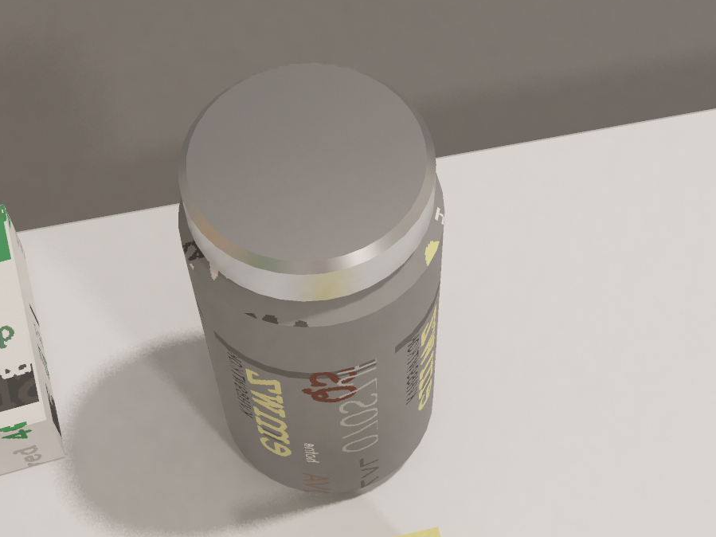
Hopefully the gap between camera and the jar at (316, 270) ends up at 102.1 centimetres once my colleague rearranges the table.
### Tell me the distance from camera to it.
27.4 centimetres

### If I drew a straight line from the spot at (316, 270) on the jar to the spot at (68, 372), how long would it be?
15.1 centimetres

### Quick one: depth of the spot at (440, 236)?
29.9 centimetres

